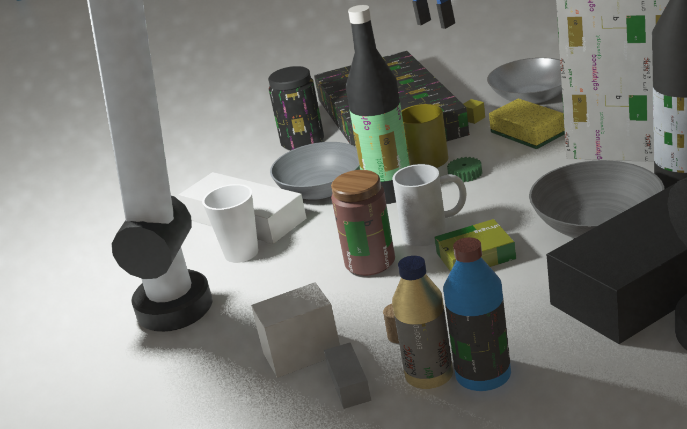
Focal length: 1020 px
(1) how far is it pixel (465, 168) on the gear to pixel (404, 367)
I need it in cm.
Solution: 48.7 cm
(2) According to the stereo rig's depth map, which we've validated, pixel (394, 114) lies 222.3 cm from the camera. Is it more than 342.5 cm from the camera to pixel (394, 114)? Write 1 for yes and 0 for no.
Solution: 0
